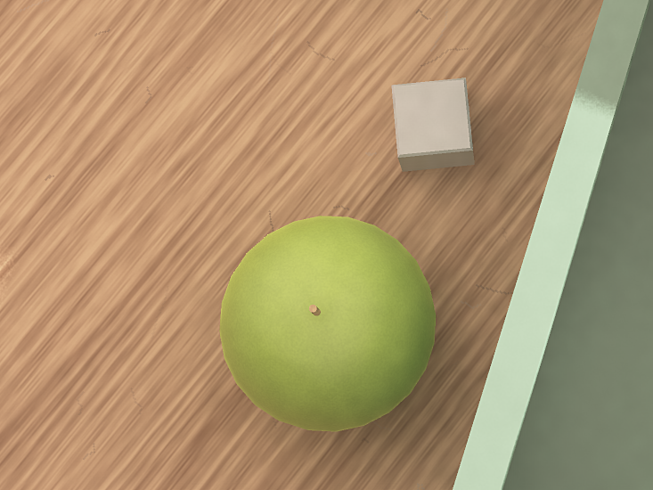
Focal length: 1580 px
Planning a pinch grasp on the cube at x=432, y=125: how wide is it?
27 mm

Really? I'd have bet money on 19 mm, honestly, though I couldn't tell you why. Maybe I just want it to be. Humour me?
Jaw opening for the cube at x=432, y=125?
27 mm

